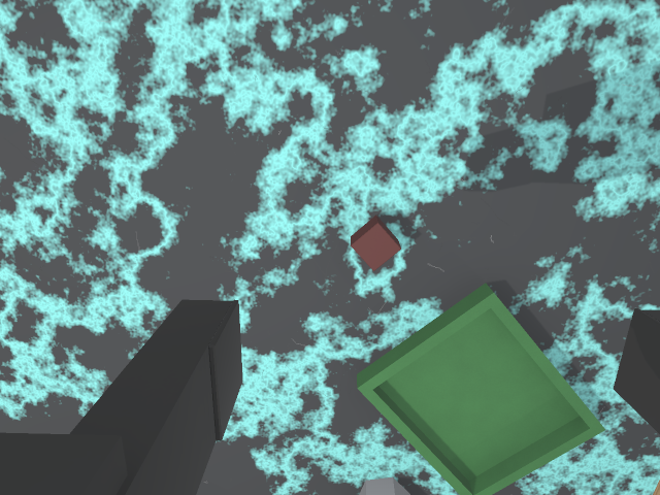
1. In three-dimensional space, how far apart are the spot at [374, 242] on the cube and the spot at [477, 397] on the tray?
0.123 m
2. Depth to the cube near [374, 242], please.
0.211 m
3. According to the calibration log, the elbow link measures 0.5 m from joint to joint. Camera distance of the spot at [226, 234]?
0.234 m
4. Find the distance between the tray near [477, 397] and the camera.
0.252 m
